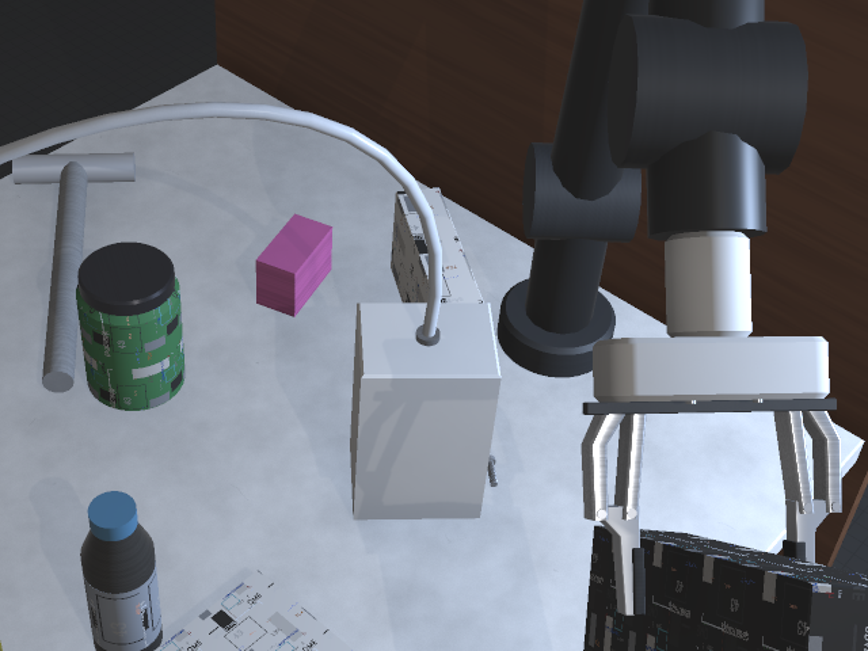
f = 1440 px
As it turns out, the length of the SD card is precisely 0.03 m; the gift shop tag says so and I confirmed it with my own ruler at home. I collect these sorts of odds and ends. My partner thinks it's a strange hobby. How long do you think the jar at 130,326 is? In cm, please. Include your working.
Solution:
Depth ≈ 112.4 cm
Opposite edges: (124, 242), (135, 409)
Apparent size = √((135 - 124)² + (409 - 242)²) = 167 px
Actual size = depth × apparent size / focal length = 112.4 × 167 / 1440 = 13.0 cm
